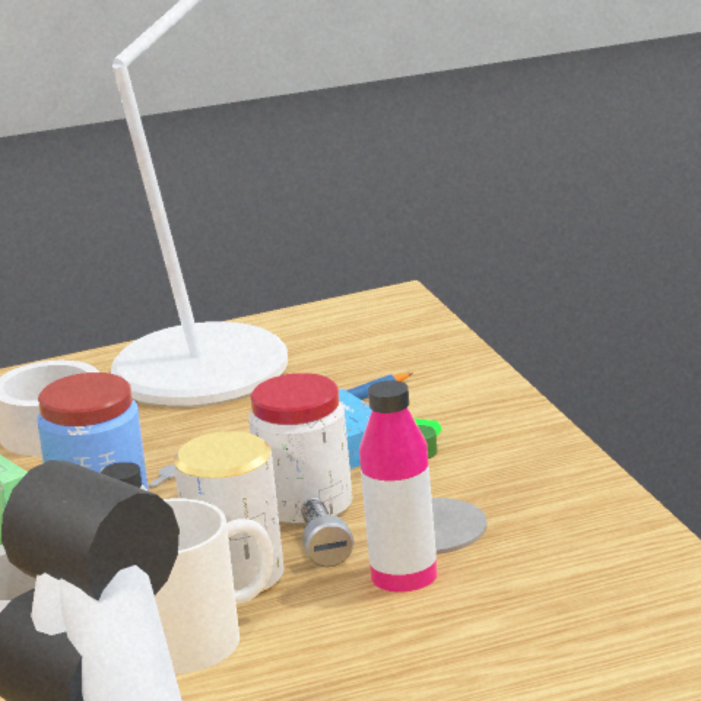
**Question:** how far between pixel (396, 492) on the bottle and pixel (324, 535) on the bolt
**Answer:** 0.09m

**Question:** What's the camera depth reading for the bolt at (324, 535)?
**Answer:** 1.95m

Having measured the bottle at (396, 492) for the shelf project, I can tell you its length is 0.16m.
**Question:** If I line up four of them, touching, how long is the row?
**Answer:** 0.64m

